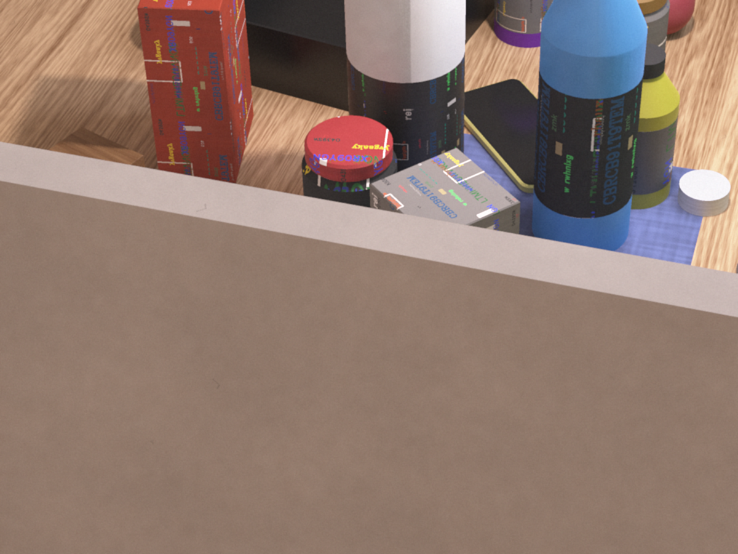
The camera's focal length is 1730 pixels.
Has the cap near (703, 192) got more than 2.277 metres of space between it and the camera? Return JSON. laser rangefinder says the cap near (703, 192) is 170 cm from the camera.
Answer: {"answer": false}
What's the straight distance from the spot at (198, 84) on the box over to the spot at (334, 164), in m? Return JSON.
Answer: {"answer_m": 0.246}
